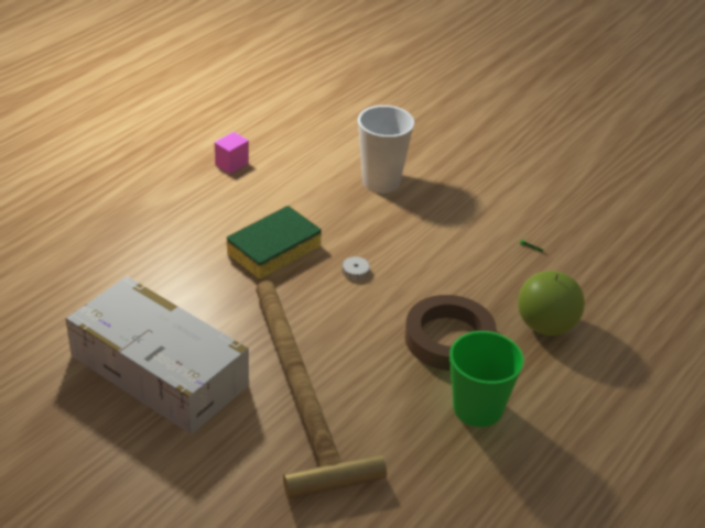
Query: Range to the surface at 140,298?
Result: 1.42 m
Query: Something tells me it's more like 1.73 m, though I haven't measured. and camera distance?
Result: 1.42 m
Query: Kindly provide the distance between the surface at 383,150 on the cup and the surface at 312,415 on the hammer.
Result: 0.46 m
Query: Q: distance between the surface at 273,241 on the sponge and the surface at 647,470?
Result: 0.56 m
